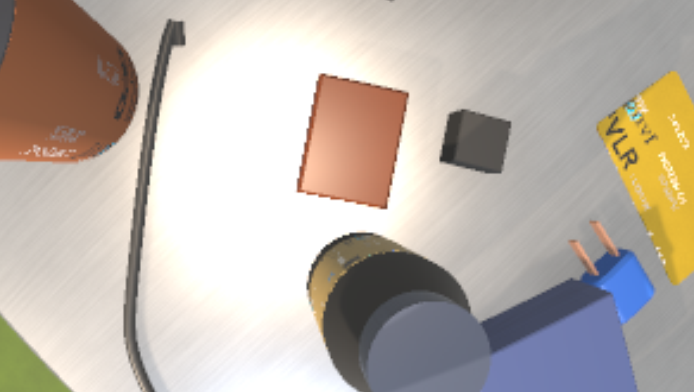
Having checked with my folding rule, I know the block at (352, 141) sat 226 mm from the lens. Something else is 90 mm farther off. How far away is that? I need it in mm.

316 mm

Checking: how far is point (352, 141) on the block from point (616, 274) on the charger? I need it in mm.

120 mm

